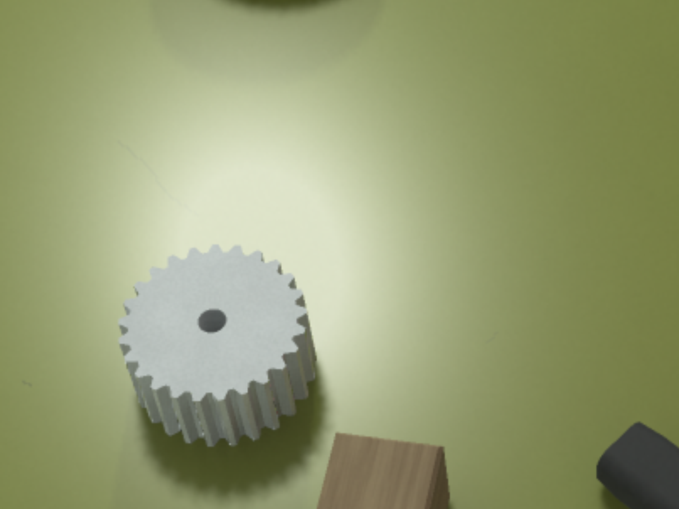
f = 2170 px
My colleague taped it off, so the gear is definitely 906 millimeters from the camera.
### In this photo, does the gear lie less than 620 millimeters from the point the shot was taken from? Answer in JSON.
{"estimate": false}

